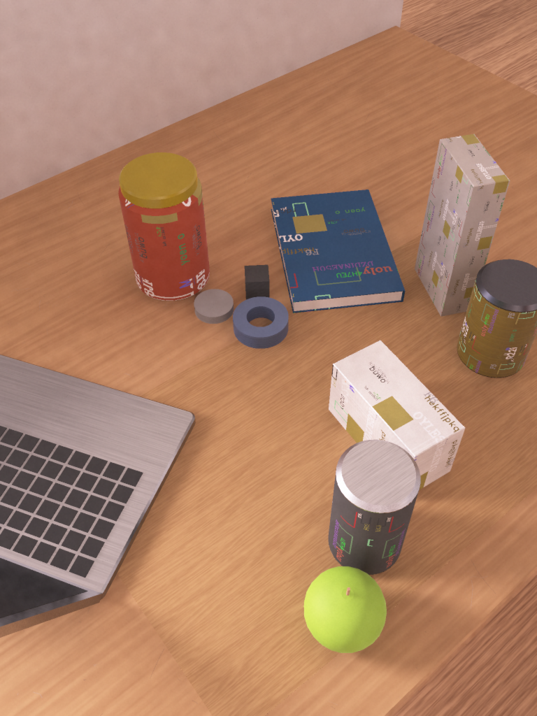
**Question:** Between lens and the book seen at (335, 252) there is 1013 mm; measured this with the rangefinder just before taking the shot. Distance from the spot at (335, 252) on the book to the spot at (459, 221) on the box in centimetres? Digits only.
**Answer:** 20.9

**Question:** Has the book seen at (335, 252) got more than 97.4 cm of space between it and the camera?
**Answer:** Yes

